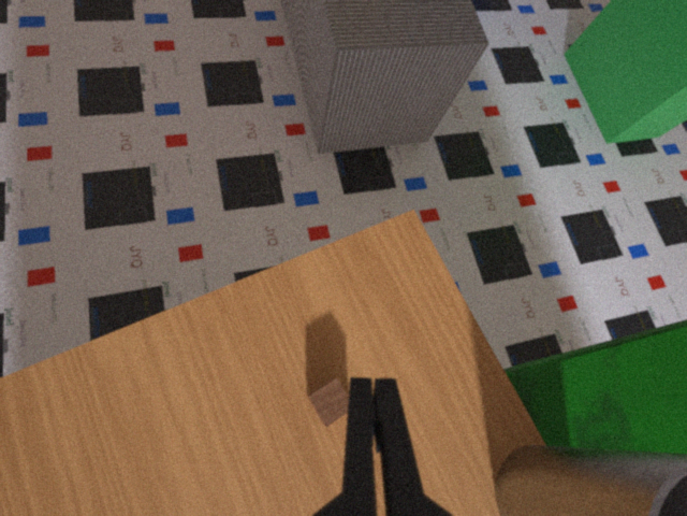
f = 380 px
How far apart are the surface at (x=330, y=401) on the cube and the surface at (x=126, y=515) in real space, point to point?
Approx. 111 mm
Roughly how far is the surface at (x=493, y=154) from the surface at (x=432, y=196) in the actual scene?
Approx. 302 mm
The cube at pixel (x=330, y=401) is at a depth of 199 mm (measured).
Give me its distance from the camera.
199 mm
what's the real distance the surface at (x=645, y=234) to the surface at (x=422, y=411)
Approx. 1518 mm
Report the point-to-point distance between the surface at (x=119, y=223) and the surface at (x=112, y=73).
Approx. 507 mm
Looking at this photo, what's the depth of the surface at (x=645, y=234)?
Approx. 1337 mm
